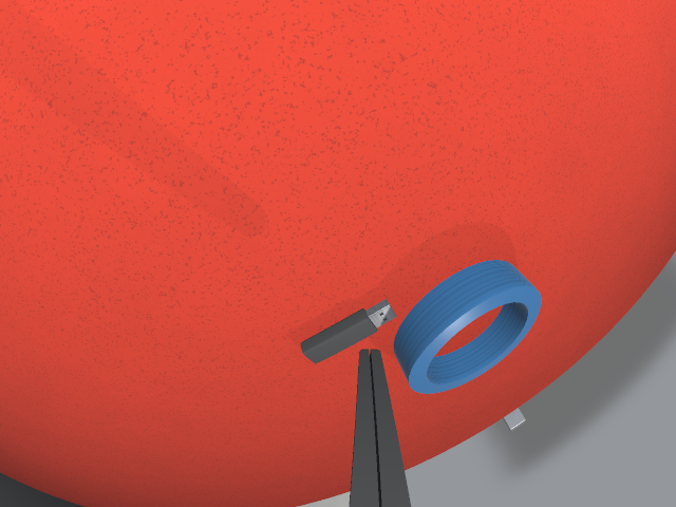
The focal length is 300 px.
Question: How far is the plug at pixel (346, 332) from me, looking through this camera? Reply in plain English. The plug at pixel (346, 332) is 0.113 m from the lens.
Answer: 0.113 m from the camera.

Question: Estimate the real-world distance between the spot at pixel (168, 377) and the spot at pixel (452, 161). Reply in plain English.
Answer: Straight line: 0.146 m.

